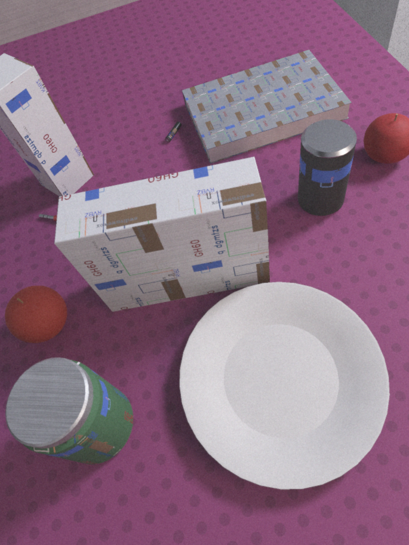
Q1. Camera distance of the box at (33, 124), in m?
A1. About 0.559 meters from the camera.

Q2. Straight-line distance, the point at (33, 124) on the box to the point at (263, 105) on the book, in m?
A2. approx 0.363 meters

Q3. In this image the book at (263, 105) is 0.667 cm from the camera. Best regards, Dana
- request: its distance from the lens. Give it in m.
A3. 0.667 cm can't be right. It looks like about 0.667 meters.

